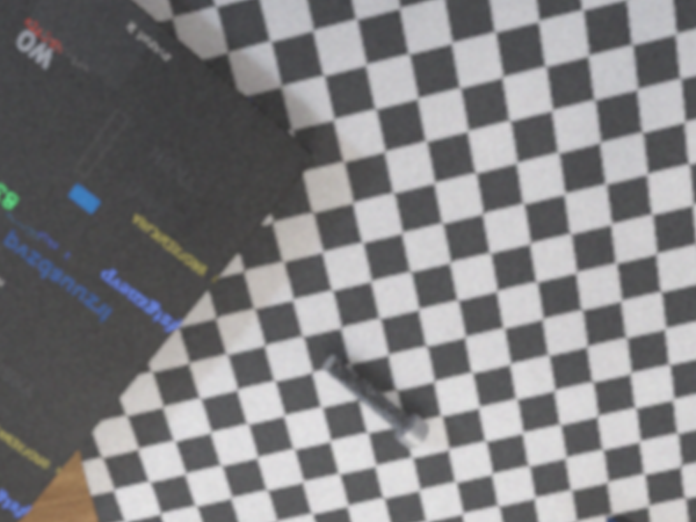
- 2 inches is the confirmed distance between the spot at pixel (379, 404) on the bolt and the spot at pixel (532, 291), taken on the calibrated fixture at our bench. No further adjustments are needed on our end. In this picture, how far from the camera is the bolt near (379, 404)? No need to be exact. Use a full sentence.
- The bolt near (379, 404) has a depth from the camera of 8 inches.
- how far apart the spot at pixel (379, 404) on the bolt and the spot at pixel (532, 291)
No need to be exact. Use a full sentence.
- In the real scene, the spot at pixel (379, 404) on the bolt and the spot at pixel (532, 291) are separated by 2 inches, point to point.
